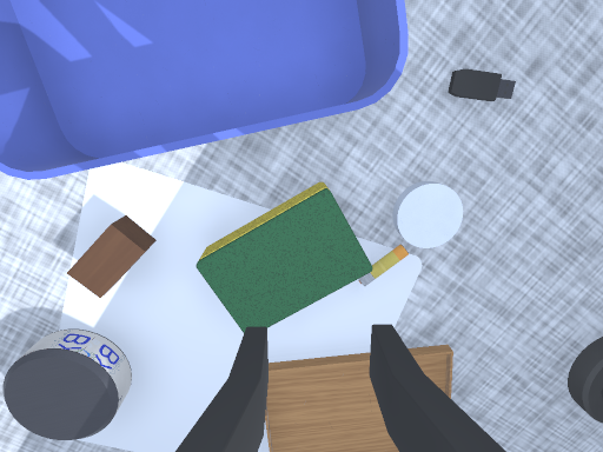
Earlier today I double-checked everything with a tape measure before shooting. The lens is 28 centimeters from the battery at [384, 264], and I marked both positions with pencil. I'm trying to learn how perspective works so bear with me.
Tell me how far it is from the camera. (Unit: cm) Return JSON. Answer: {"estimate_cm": 28}
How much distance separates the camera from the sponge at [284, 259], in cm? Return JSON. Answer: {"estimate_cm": 24.7}
